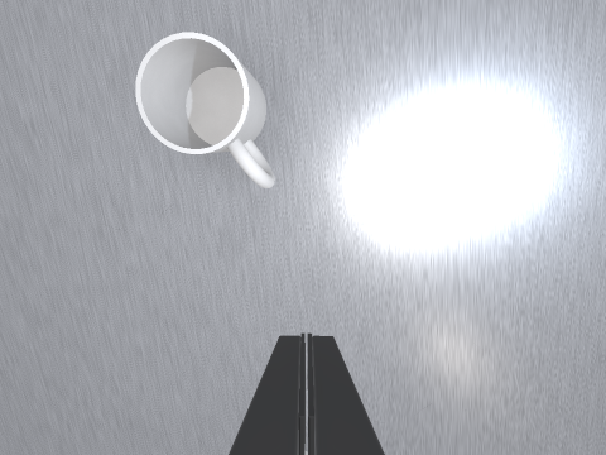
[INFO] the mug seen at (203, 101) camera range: 270 millimeters
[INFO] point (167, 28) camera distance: 262 millimeters
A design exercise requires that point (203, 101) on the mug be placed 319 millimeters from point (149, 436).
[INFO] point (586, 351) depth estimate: 316 millimeters
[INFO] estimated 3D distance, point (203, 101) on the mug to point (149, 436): 328 millimeters
